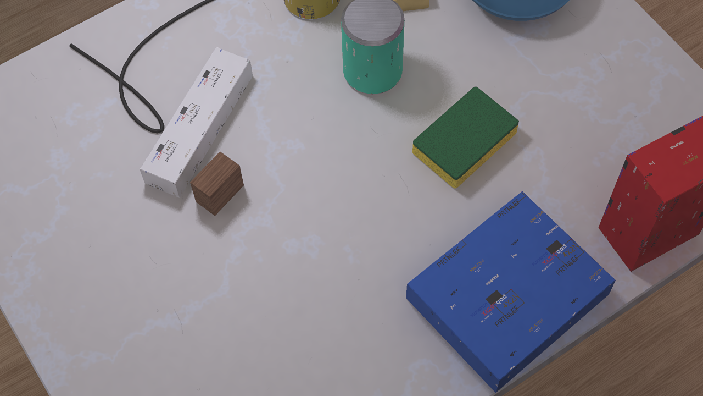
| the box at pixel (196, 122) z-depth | 4.4 feet |
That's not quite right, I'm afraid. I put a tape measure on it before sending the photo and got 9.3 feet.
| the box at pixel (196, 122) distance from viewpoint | 9.3 feet |
